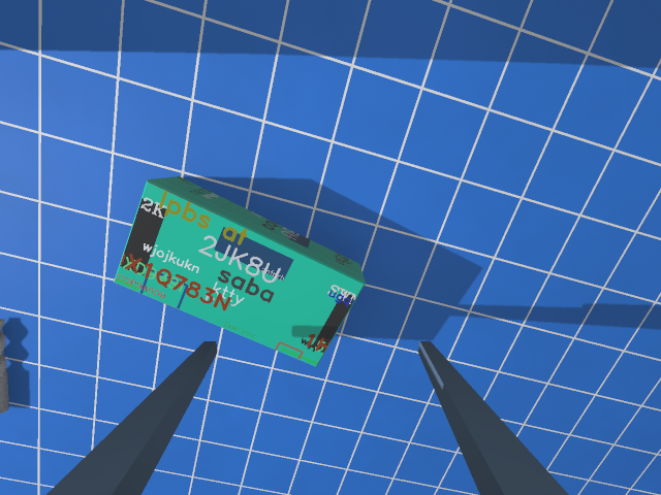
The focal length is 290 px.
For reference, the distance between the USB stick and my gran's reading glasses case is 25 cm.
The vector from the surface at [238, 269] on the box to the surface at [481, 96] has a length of 16 cm.
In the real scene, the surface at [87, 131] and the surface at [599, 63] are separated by 29 cm, point to point.
